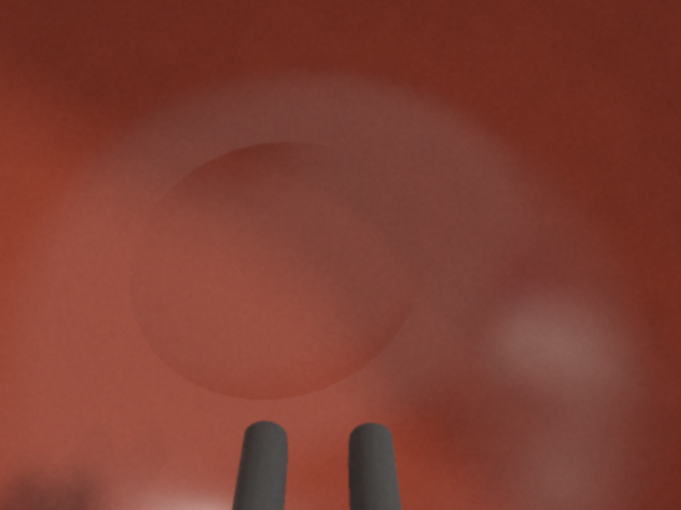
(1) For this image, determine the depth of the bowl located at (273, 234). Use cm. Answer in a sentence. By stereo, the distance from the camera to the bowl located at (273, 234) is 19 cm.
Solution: You said it's 19 cm.
